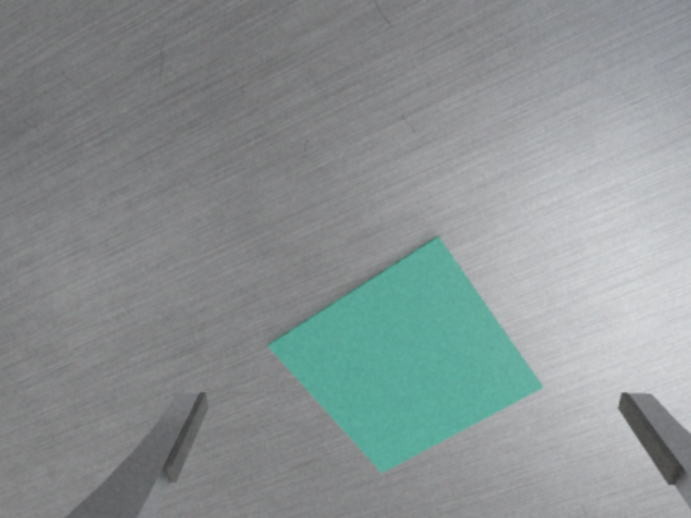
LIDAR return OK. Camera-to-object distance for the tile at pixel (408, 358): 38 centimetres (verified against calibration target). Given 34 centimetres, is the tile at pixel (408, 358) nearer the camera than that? no
